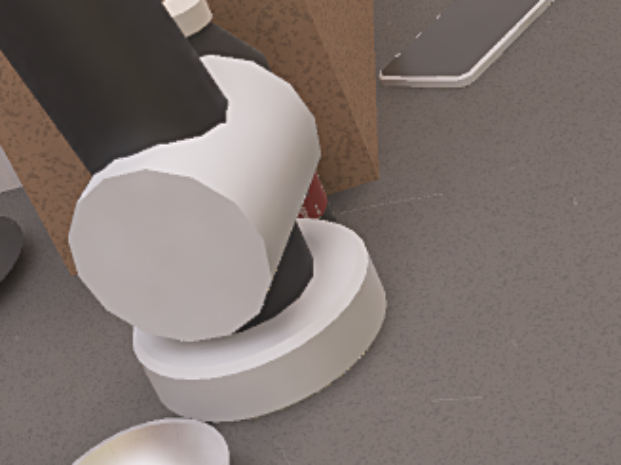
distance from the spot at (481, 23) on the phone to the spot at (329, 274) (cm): 30.3
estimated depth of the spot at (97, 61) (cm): 64.7
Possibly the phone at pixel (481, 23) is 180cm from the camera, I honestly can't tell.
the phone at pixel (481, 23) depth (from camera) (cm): 96.8
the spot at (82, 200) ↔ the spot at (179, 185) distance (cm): 4.9
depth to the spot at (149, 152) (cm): 66.3
